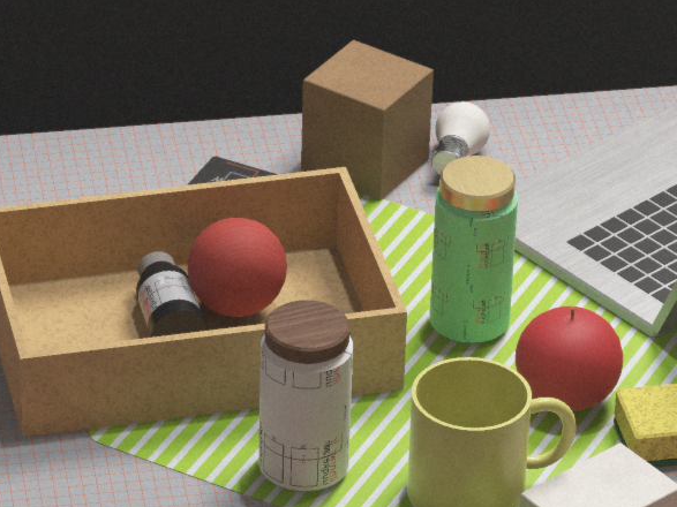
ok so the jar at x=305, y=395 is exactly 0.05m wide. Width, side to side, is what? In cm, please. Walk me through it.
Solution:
Actual size ≈ 5.0 cm, as given
Answer: 5.0 cm
